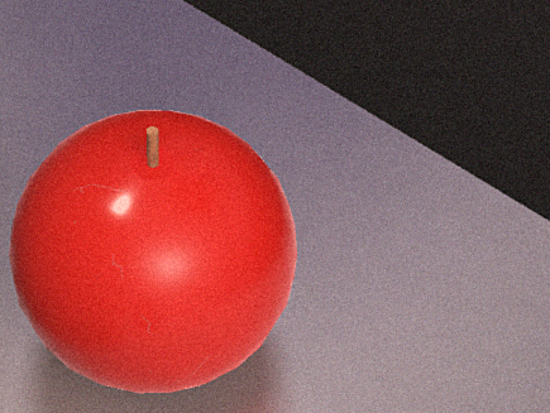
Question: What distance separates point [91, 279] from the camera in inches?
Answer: 10.4 in

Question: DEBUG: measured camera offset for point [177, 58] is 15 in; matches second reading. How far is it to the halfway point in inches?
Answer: 7.5 in

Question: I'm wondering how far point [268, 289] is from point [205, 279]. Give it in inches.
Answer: 0.7 in

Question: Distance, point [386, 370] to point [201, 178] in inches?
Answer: 3 in

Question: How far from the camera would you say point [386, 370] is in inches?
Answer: 12.4 in

